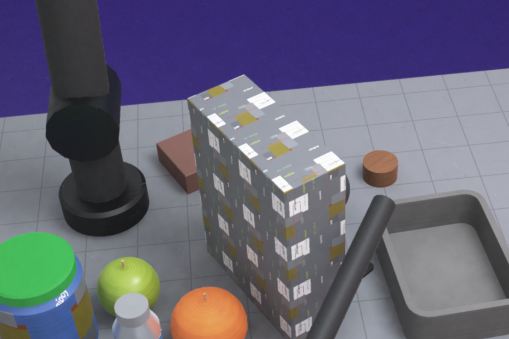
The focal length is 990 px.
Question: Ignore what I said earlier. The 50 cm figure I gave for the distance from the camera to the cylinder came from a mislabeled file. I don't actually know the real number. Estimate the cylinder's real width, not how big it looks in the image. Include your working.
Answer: Depth ~ 109.3 cm
Edge pixels: (363, 168), (397, 169)
Size in the image = sqrt((397 - 363)**2 + (169 - 168)**2) = 34 px
Physical size = depth * size in the image / focal length = 109.3 * 34 / 990 = 3.8 cm
